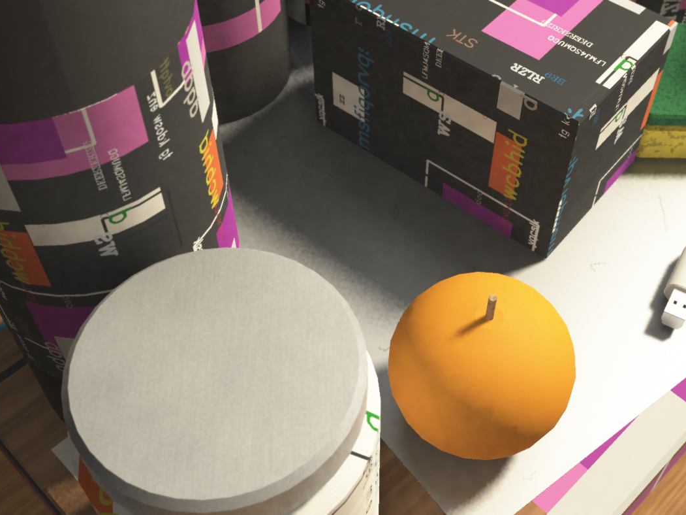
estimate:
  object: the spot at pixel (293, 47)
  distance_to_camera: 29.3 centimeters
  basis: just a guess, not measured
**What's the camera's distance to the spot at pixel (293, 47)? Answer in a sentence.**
The distance from the camera to the spot at pixel (293, 47) is 43.9 centimeters.

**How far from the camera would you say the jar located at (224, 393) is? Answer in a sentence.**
The depth of the jar located at (224, 393) is 21.3 centimeters.

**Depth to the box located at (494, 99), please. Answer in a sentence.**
The z-distance from the camera to the box located at (494, 99) is 32.3 centimeters.

